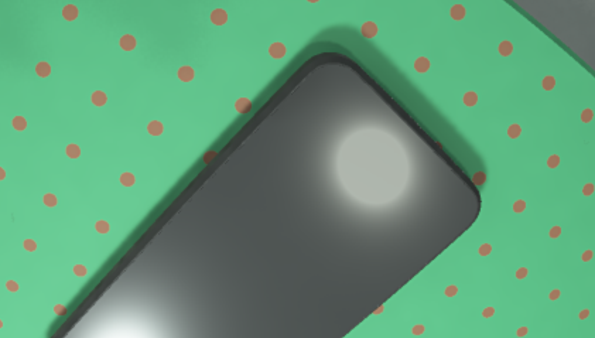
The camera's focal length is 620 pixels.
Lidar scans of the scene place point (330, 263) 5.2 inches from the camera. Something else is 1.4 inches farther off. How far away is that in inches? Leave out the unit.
6.6
